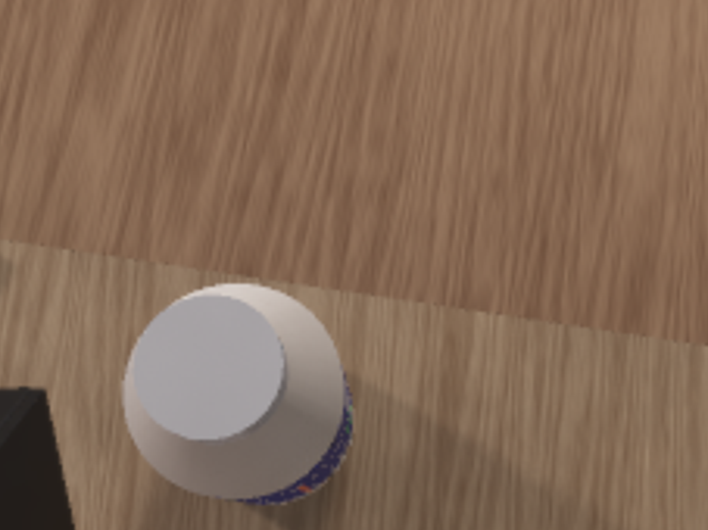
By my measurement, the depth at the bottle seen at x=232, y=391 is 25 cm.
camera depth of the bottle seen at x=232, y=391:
25 cm.
